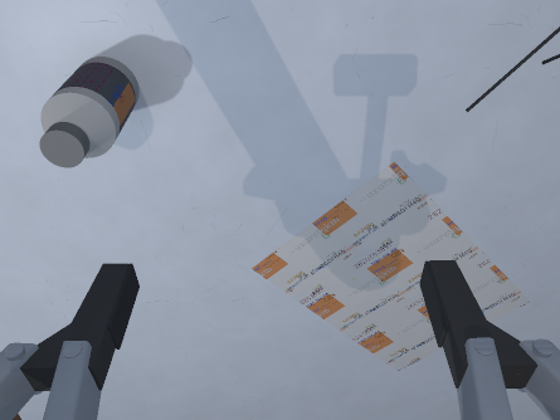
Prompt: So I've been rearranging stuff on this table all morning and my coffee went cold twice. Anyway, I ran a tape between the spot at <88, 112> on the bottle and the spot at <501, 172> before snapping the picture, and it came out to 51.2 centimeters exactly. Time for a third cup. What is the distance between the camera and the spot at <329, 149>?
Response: about 59.2 centimeters

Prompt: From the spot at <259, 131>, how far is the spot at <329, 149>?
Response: about 9.2 centimeters

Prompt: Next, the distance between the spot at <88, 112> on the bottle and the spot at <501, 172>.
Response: 51.2 centimeters

